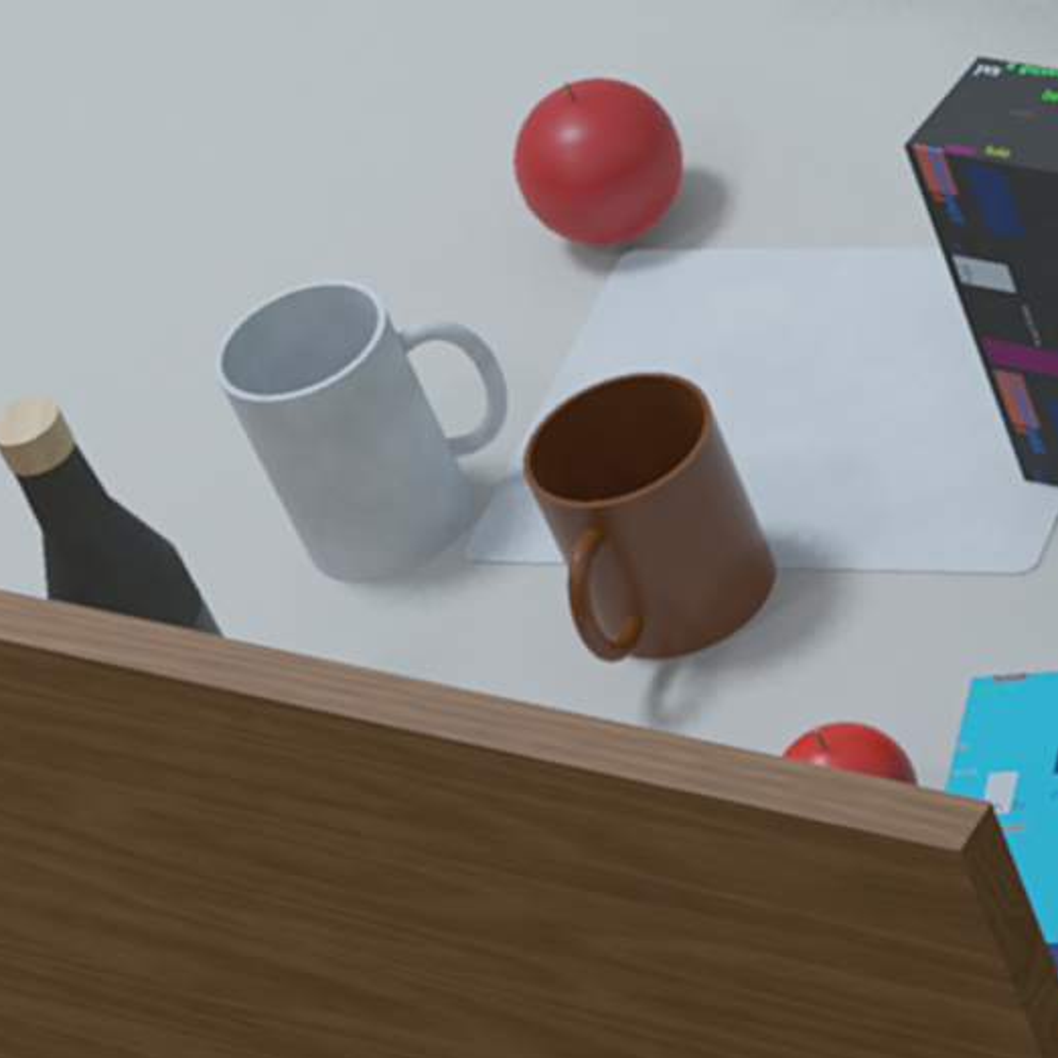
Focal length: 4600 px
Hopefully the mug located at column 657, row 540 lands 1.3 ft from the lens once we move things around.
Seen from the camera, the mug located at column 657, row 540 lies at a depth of 6.5 ft.
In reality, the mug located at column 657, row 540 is 0.3 ft wide.
